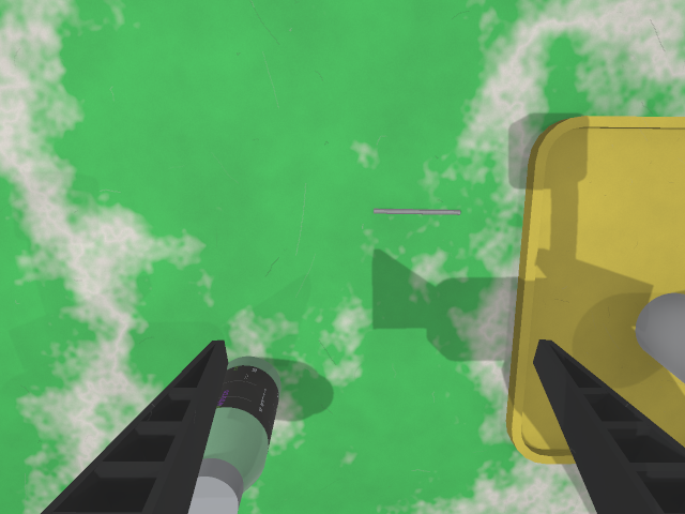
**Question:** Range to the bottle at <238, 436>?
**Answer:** approx. 9.1 inches

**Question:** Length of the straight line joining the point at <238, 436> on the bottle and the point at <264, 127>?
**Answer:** approx. 7.1 inches

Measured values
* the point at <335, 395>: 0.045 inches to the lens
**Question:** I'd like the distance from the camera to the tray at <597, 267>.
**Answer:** approx. 12 inches

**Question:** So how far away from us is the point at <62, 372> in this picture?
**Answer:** approx. 12.3 inches

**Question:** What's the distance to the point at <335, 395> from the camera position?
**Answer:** About 12.7 inches, going by the photo. Is 0.045 inches a typo?

